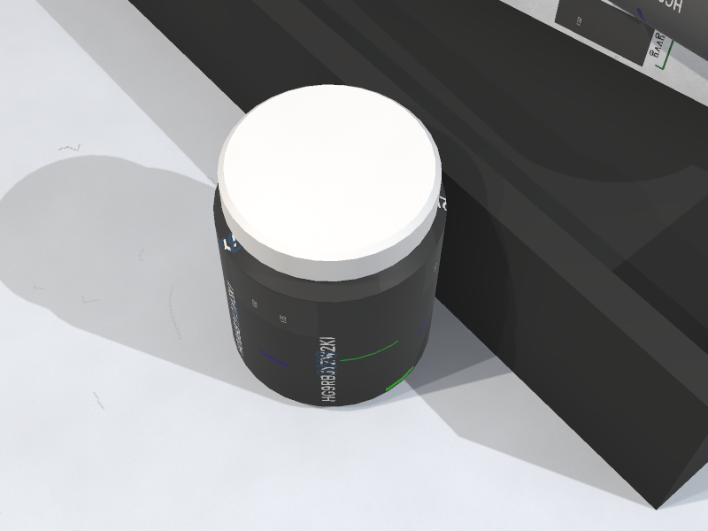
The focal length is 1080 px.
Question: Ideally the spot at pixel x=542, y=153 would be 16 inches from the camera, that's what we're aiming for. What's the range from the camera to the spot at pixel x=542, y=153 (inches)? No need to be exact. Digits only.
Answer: 18

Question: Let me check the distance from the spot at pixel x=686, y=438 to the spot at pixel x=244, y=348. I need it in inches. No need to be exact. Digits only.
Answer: 6

